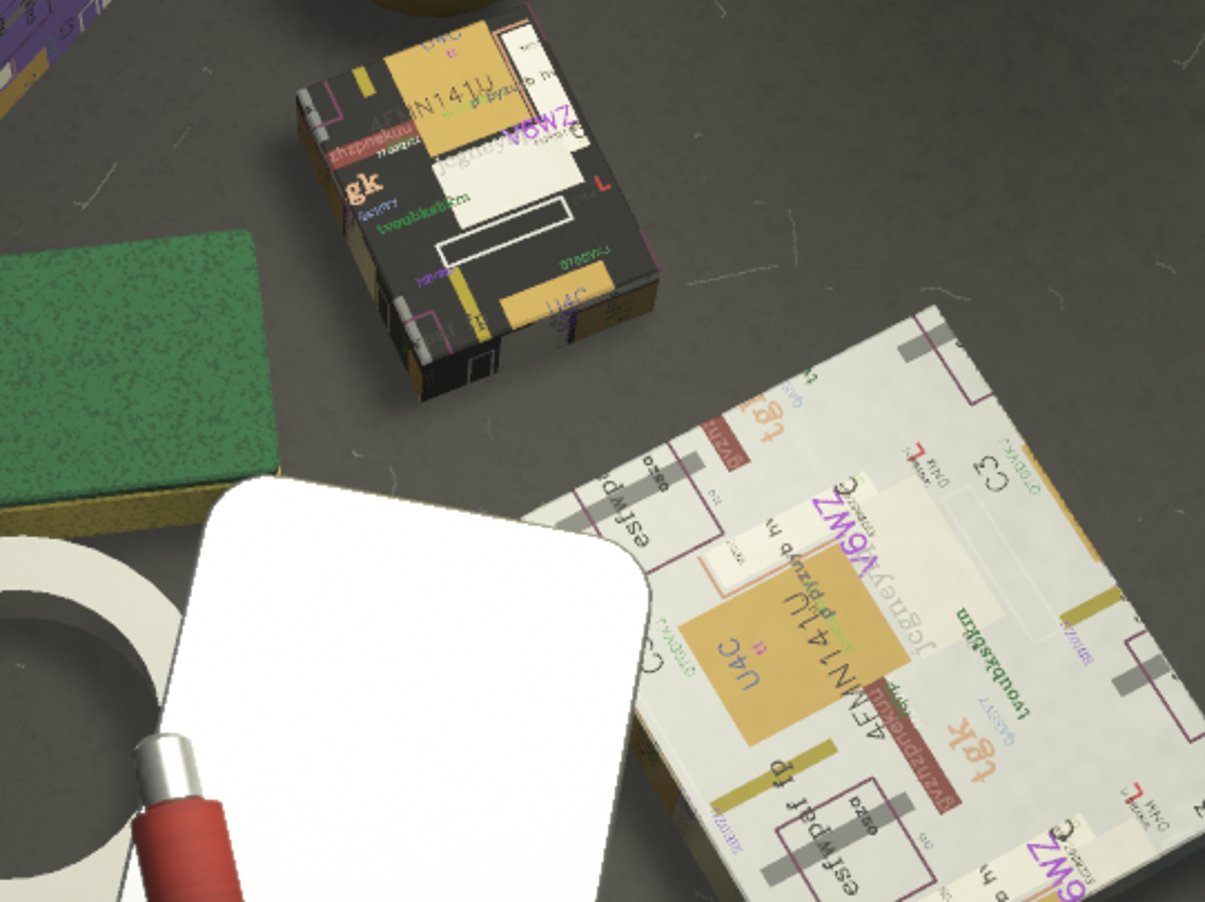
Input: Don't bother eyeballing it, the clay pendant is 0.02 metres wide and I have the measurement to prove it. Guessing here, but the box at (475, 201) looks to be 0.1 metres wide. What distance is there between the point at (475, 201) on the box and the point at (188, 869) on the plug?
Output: 0.37 metres
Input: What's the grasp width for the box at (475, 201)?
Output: 0.07 metres
